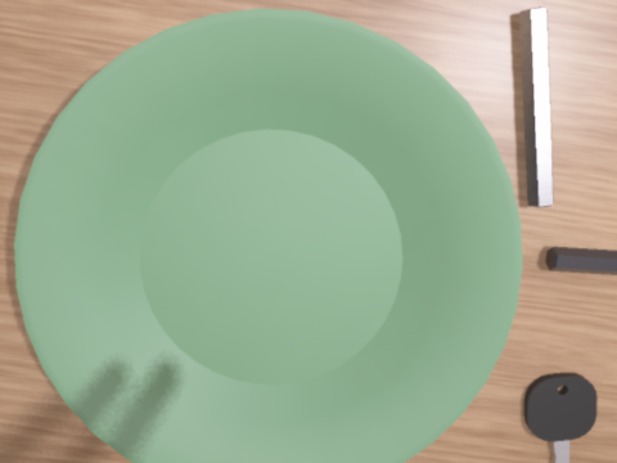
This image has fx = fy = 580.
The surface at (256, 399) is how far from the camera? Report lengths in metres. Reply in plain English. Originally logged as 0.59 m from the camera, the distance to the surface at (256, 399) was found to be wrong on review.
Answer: Somewhere near 0.22 m.
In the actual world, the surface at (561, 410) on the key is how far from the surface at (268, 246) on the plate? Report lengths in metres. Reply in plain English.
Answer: That's roughly 0.132 m.
